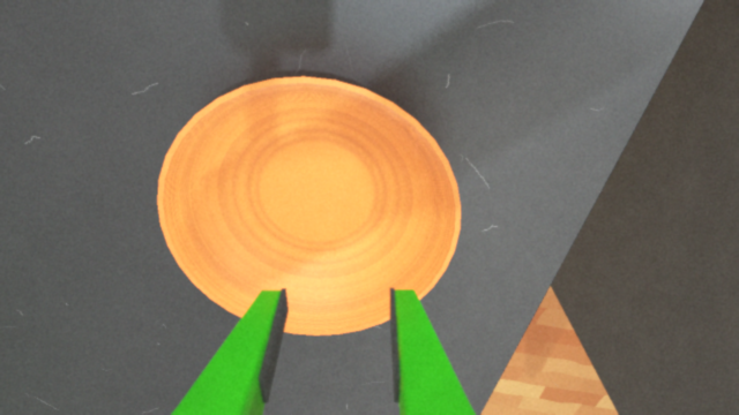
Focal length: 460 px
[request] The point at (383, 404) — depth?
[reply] 425 millimeters
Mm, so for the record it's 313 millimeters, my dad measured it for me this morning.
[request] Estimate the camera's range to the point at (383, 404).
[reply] 313 millimeters
